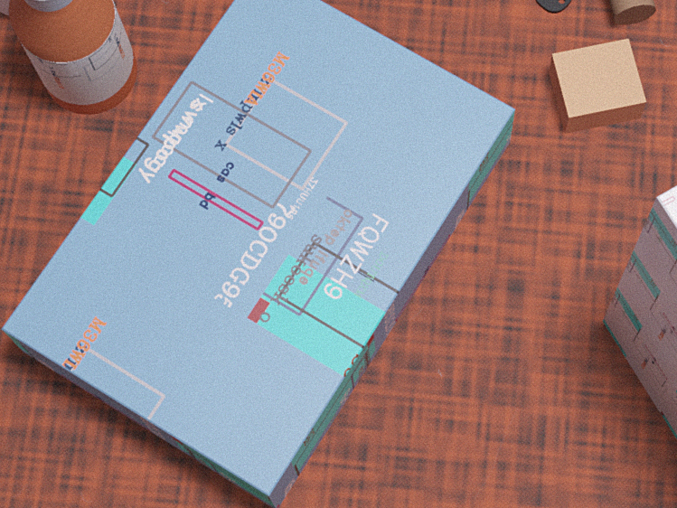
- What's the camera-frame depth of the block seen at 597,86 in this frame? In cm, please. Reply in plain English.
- 89.6 cm.
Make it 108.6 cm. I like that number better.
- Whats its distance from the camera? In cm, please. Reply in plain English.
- It's 89.6 cm away.
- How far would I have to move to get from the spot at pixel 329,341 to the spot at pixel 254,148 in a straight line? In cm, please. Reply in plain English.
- I get 11.3 cm.
